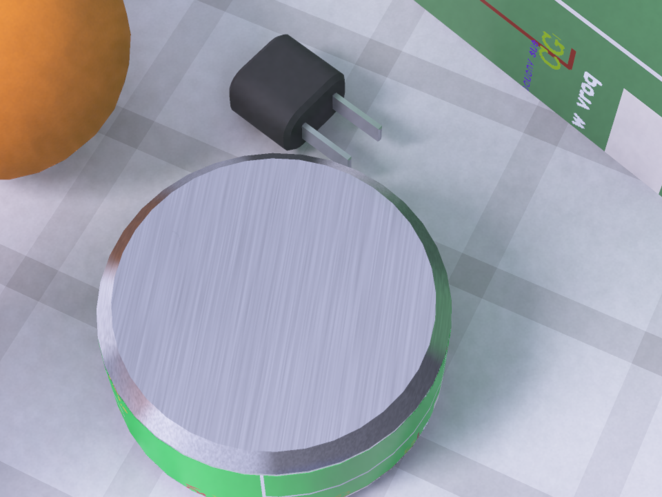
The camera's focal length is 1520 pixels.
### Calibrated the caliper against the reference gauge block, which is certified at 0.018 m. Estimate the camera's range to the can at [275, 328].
0.356 m

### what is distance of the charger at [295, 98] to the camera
0.406 m

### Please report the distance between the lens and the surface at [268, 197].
0.372 m

